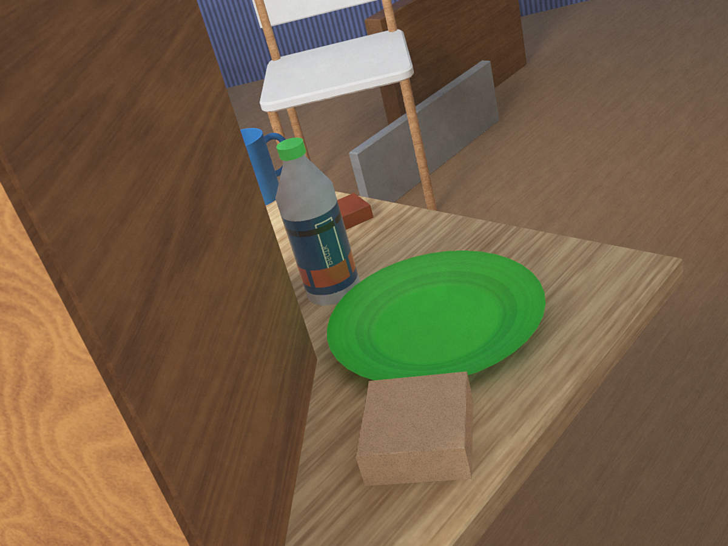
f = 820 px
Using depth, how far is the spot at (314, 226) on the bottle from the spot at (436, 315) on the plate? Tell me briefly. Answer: Just about 6.6 inches.
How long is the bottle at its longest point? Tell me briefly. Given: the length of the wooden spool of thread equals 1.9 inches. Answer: Approximately 7.8 inches.
